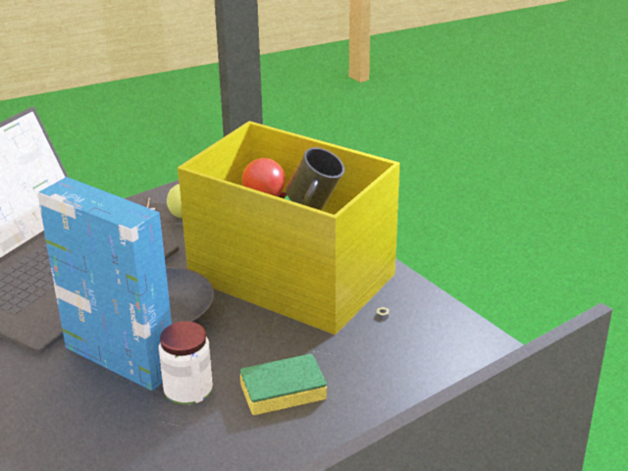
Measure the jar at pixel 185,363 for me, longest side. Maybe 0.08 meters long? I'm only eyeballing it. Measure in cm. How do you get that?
Depth ≈ 142.7 cm
Opposite edges: (181, 321), (189, 403)
Size in pixels = sqrt((189 - 181)^2 + (403 - 321)^2) = 82 px
Focal length ≈ 980 px
Actual size = depth * size in pixels / focal length = 142.7 * 82 / 980 = 11.9 cm
